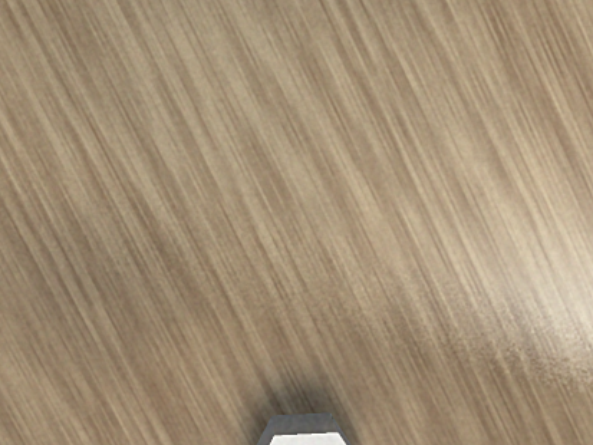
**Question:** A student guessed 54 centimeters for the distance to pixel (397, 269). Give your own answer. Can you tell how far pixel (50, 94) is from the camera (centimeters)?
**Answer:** 21.3 centimeters

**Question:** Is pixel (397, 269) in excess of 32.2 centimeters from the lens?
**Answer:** No

